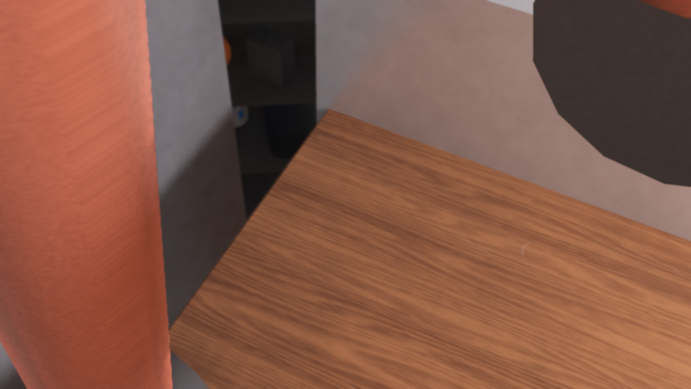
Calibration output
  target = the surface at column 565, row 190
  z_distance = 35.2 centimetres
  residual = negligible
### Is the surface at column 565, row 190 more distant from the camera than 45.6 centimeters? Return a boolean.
false

